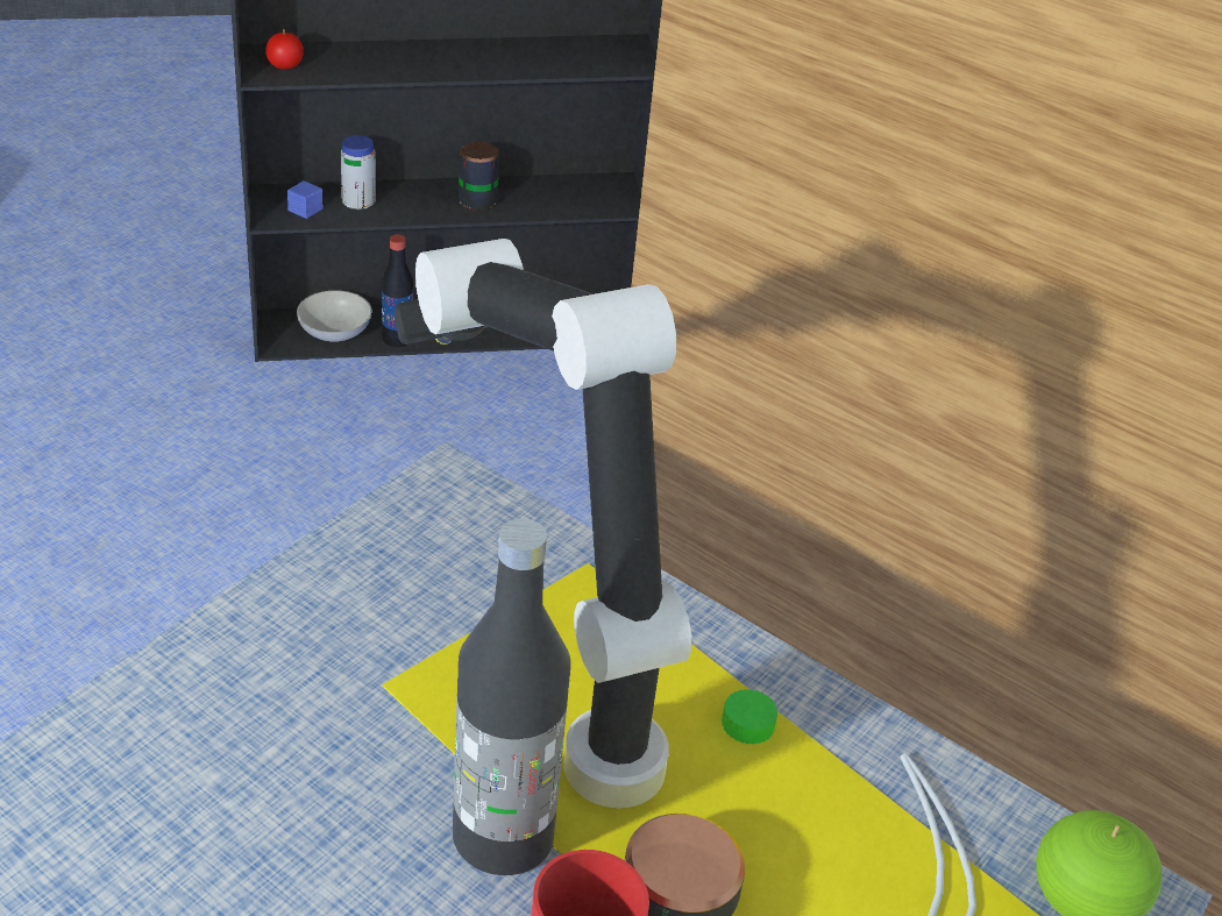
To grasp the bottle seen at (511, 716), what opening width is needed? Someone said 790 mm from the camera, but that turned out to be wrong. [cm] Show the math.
Distance from the camera ≈ 109.3 cm
Edge pixels: (457, 692), (567, 701)
Span in the image = √((567 - 457)² + (701 - 692)²) = 110 px
Focal length ≈ 1630 px
Real span = distance from the camera · span in the image / focal length = 109.3 · 110 / 1630 = 7.4 cm
